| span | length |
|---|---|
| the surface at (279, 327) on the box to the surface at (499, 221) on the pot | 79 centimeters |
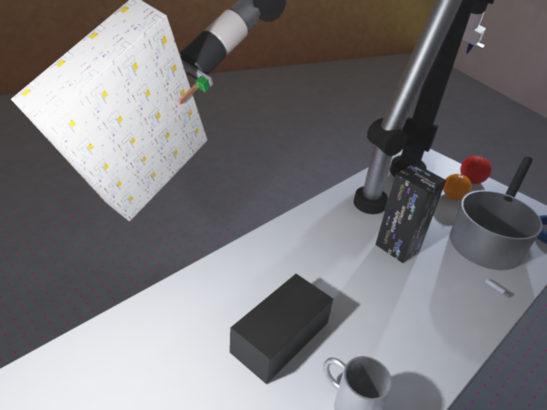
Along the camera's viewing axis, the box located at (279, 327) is 89.9 centimeters out.
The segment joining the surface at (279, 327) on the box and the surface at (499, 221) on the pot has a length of 79 centimeters.
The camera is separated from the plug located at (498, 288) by 113.3 centimeters.
